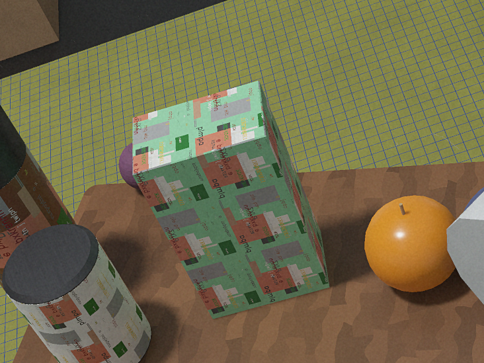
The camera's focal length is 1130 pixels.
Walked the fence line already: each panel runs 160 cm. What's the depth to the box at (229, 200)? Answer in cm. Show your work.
Actual size: about 10.8 cm
Edge pixels: (163, 230), (297, 175)
Apparent size = sqrt((297 - 163)^2 + (230 - 175)^2) = 145 px
Depth = focal length * actual size / apparent size = 1130 * 10.8 / 145 = 84.2 cm
